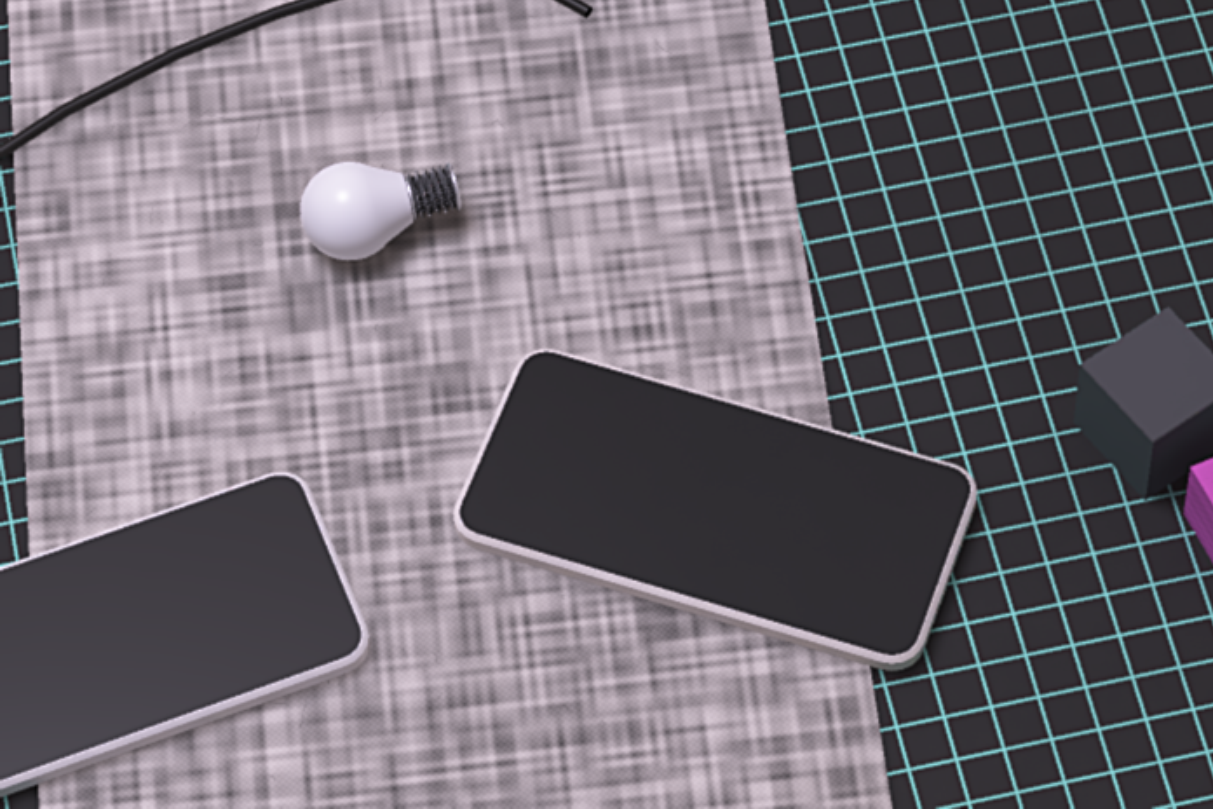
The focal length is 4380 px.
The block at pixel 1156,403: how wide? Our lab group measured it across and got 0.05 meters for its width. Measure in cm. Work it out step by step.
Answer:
True size: about 5.0 cm (given)
So the width is 5.0 cm.
